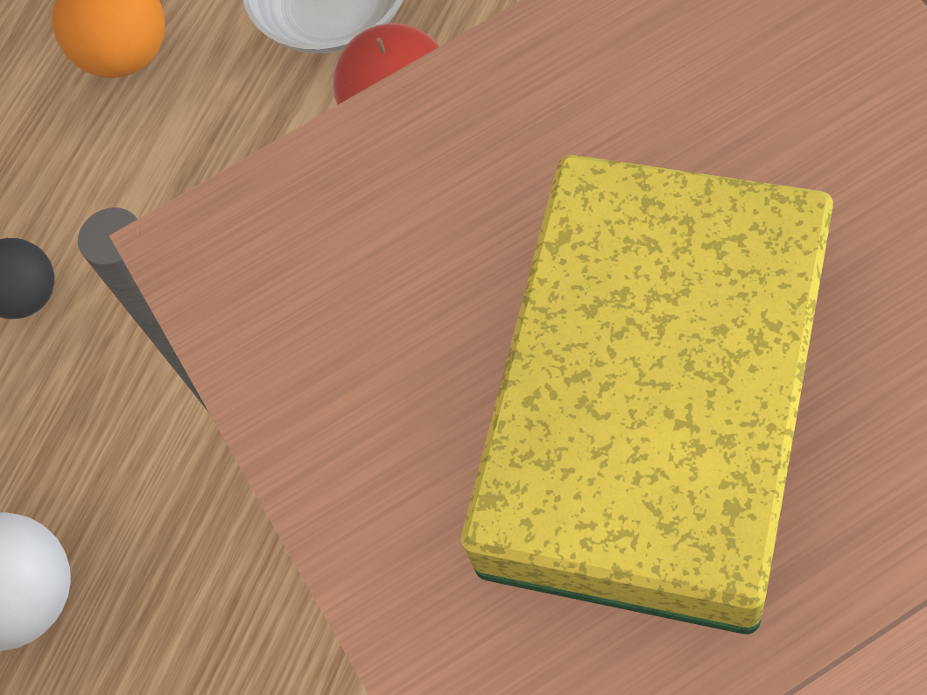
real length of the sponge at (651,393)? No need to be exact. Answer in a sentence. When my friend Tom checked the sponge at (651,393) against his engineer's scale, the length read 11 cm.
It's 11 cm.
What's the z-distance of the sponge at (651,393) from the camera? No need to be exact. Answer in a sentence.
That's 34 cm.
